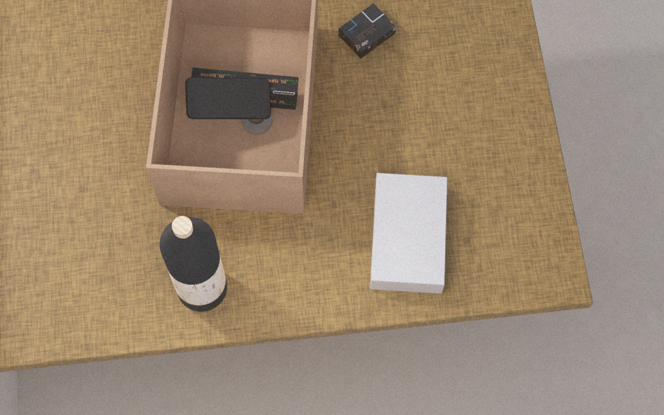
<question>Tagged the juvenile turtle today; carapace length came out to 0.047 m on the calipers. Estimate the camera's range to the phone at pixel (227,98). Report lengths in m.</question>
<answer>2.04 m</answer>
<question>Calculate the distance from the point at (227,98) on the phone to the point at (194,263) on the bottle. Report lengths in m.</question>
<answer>0.39 m</answer>
